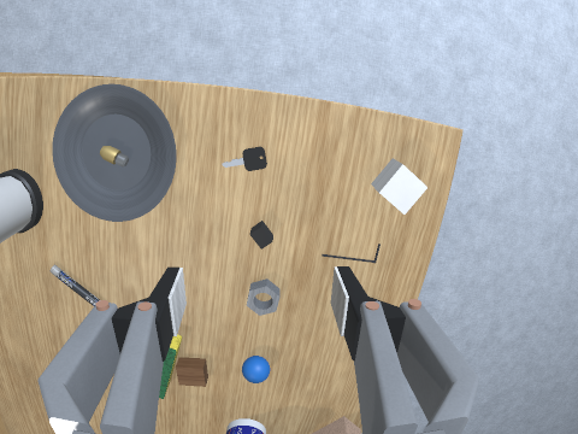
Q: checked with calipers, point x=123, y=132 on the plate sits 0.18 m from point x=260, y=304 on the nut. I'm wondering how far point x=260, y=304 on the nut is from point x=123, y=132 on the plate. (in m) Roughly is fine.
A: 0.18 m, going by the figure you gave.
